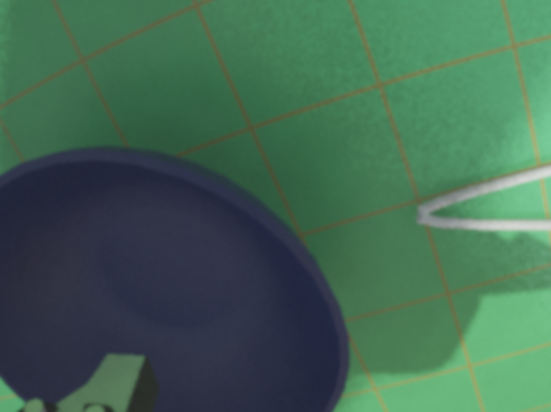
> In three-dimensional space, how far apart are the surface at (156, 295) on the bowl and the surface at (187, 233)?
34 mm
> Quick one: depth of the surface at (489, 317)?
205 mm
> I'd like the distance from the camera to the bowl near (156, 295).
213 mm
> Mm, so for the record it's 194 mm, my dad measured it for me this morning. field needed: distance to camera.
194 mm
